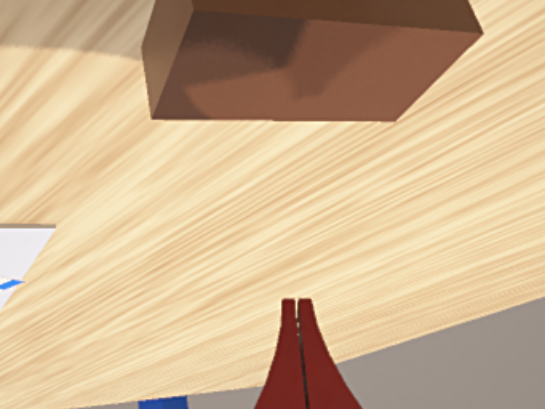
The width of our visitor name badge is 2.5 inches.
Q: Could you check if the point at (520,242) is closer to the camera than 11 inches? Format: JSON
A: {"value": false}
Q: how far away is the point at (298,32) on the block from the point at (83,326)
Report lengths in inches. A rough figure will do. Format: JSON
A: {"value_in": 12}
